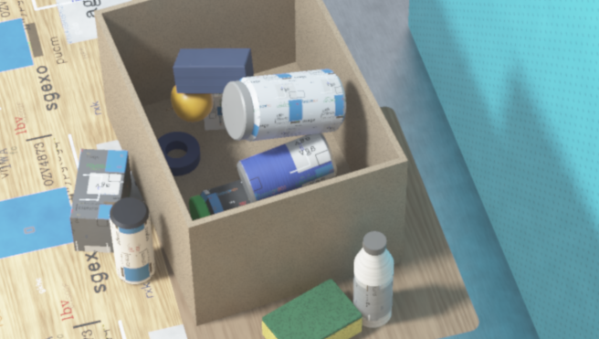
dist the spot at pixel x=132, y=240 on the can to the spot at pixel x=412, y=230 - 0.4 m
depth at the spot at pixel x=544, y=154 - 3.36 m
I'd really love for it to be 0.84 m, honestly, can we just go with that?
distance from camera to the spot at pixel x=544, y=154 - 3.36 m
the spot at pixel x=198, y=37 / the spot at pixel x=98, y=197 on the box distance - 0.29 m
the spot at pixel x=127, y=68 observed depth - 2.95 m
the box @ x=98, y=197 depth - 2.83 m
